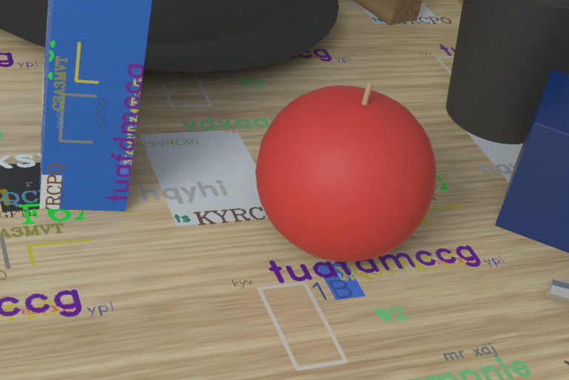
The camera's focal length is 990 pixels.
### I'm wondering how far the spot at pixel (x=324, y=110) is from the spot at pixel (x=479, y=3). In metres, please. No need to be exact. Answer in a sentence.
A straight line from the spot at pixel (x=479, y=3) to the spot at pixel (x=324, y=110) would be 0.15 m long.

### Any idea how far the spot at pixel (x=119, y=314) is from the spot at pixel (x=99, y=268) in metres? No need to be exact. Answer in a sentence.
The straight-line distance between the spot at pixel (x=119, y=314) and the spot at pixel (x=99, y=268) is 0.03 m.

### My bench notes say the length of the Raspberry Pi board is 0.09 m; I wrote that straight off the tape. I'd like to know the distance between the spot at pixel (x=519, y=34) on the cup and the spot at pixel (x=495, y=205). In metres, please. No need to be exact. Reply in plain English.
Straight-line distance, the spot at pixel (x=519, y=34) on the cup to the spot at pixel (x=495, y=205): 0.09 m.

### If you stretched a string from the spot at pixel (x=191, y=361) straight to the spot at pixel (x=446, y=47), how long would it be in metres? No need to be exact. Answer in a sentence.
A string stretched from the spot at pixel (x=191, y=361) to the spot at pixel (x=446, y=47) would measure 0.33 m.

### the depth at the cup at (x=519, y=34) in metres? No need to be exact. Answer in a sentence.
Measured from the camera, the cup at (x=519, y=34) is 0.5 m away.

